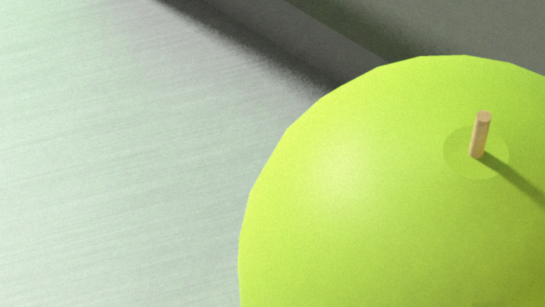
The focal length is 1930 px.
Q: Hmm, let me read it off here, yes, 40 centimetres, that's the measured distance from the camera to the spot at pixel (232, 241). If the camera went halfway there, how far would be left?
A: 20 centimetres
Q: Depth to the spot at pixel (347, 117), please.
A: approx. 34 centimetres
